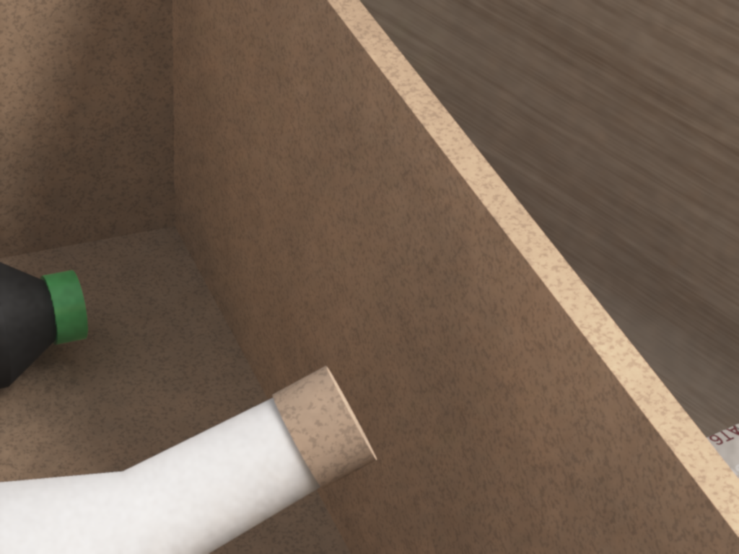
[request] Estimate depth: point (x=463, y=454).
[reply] Approx. 59.5 centimeters
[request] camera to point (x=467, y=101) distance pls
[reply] Approx. 89.7 centimeters
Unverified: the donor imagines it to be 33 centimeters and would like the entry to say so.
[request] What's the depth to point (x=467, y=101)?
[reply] Approx. 89.7 centimeters
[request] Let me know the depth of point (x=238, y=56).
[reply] Approx. 74.4 centimeters
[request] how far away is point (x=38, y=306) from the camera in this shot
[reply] Approx. 77.5 centimeters
